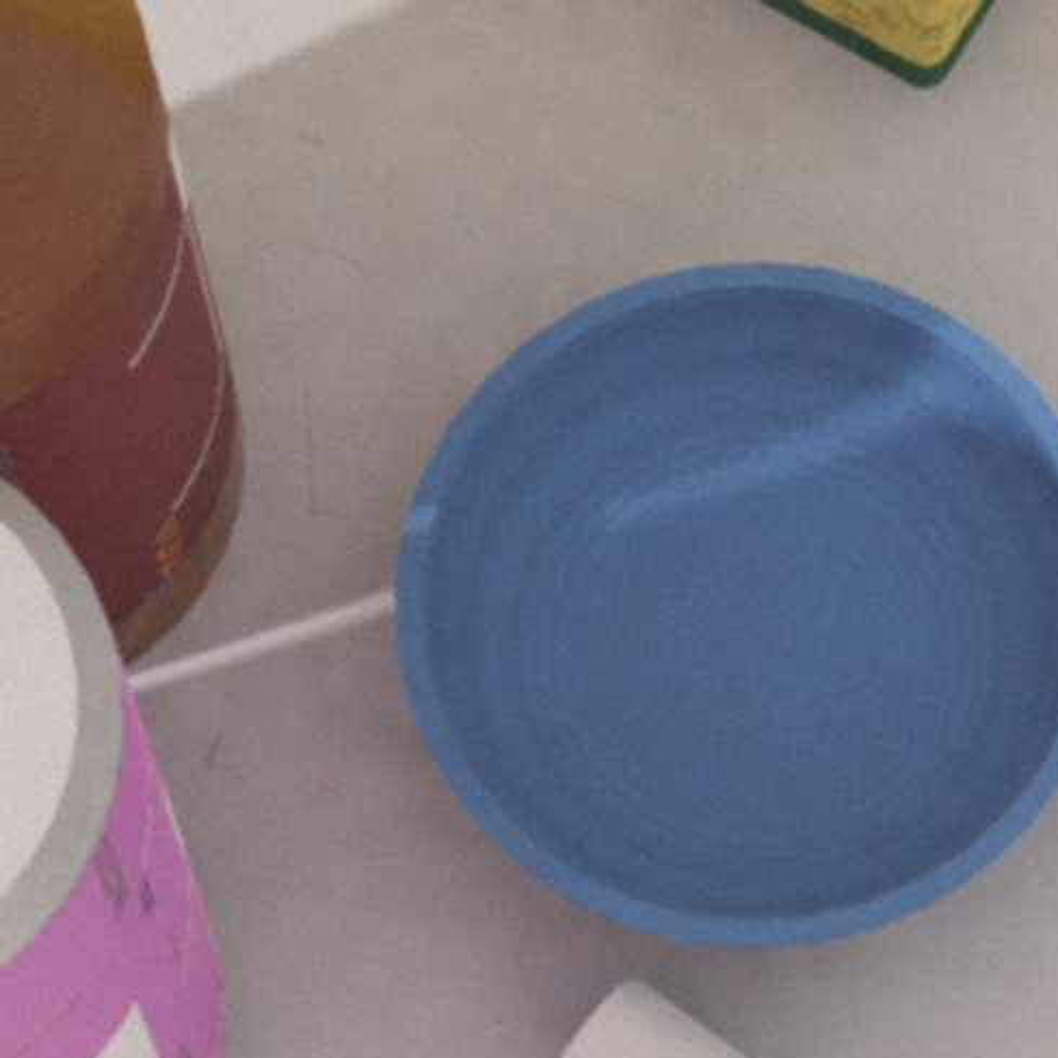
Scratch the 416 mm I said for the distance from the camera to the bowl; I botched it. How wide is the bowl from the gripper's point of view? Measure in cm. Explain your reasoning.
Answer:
Distance from the camera ≈ 76.2 cm
Endpoints: (507, 851), (1003, 355)
Apparent size = √((1003 − 507)² + (851 − 355)²) = 701 px
Focal length ≈ 6640 px
Physical size = distance from the camera × apparent size / focal length = 76.2 × 701 / 6640 = 8.0 cm
